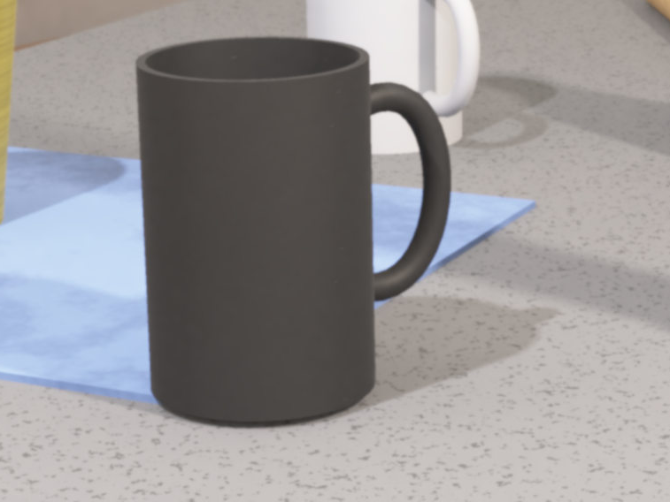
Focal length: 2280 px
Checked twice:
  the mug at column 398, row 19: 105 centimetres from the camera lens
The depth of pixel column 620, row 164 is 104 centimetres.
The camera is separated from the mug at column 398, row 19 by 105 centimetres.
